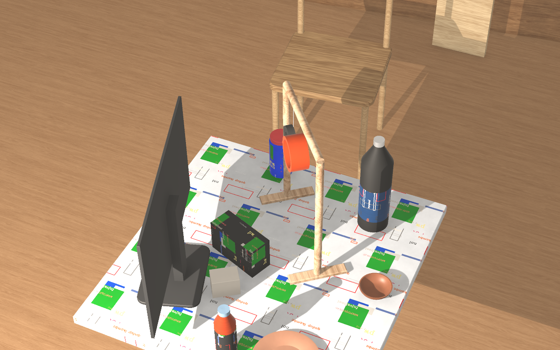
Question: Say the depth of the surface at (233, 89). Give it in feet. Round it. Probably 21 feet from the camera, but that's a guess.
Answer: Around 16 feet

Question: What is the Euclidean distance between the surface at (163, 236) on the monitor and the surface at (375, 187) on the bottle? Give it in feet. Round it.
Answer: Around 2 feet

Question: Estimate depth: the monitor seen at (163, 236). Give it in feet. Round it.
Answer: Around 8 feet

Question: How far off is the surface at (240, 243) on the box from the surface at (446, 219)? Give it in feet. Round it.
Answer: Around 5 feet

